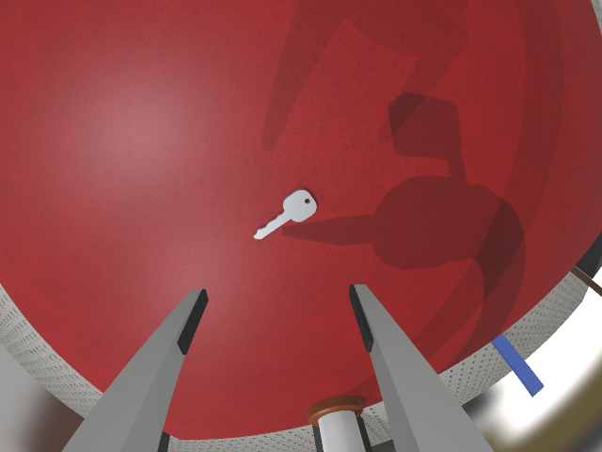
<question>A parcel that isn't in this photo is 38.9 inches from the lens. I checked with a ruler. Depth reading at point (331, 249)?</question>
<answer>Roughly 7.8 inches</answer>
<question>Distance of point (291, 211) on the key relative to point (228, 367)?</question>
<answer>Roughly 8.1 inches</answer>
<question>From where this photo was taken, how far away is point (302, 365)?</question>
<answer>Roughly 10.2 inches</answer>
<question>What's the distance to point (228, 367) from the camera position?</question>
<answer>Roughly 9.8 inches</answer>
